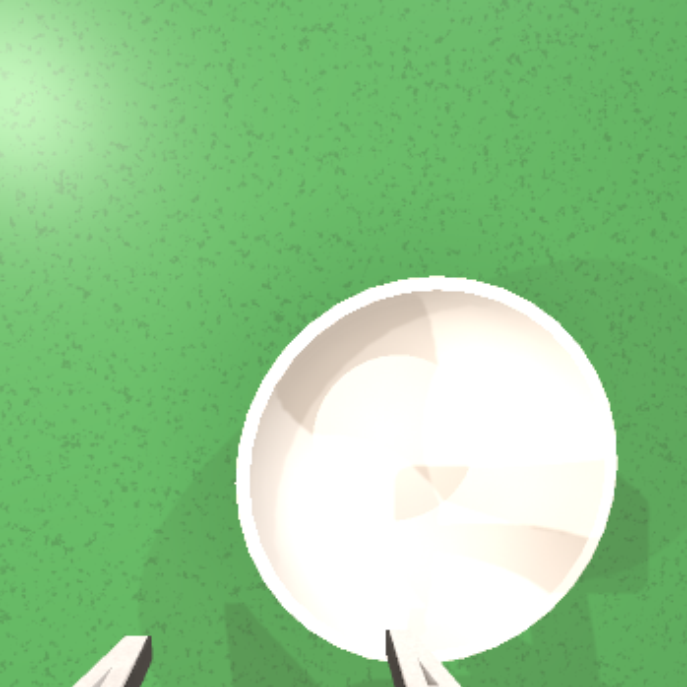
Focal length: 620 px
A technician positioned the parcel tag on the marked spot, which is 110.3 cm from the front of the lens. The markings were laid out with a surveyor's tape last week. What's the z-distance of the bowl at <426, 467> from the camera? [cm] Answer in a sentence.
The z-distance from the camera to the bowl at <426, 467> is 18.3 cm.

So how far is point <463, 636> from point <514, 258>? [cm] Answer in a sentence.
The vector from point <463, 636> to point <514, 258> has a length of 10.4 cm.

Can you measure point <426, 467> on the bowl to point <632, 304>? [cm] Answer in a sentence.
The distance from point <426, 467> on the bowl to point <632, 304> is 8.1 cm.

